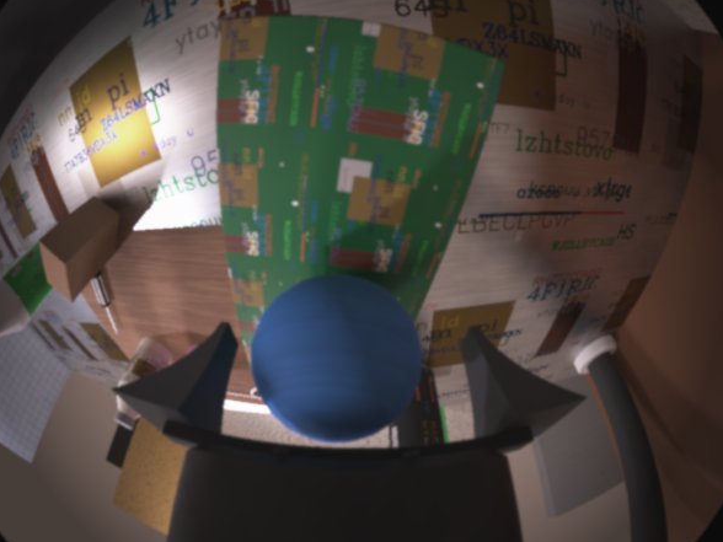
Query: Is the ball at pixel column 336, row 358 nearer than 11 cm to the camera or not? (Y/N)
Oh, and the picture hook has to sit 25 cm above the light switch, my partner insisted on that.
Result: Y
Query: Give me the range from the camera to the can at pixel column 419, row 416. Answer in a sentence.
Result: It's roughly 27.1 cm from the lens.
